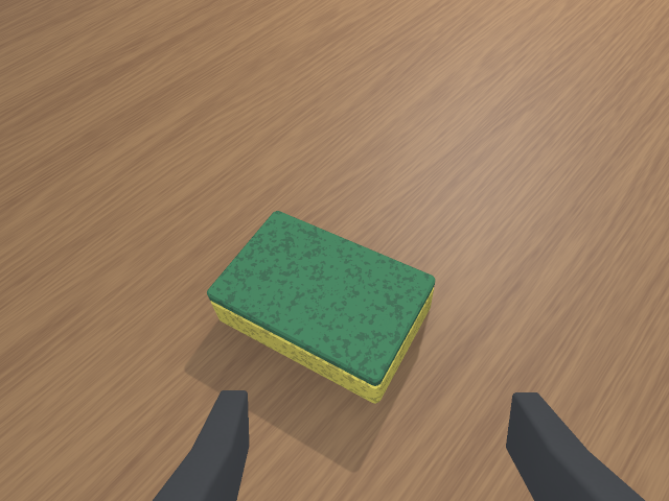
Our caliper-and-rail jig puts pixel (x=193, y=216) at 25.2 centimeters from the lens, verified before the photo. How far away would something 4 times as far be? 100.8 centimeters
